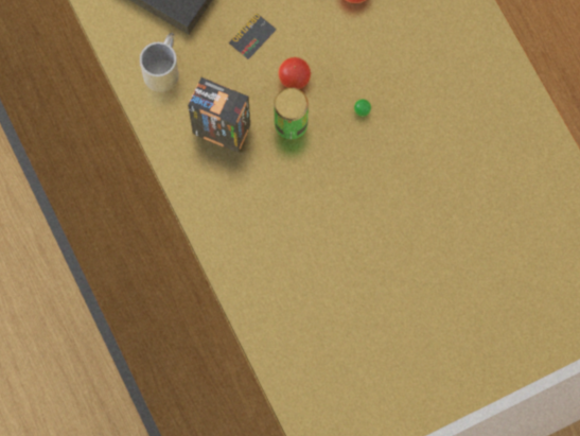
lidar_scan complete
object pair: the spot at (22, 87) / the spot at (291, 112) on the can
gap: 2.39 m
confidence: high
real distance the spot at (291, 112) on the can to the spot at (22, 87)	2.39 m
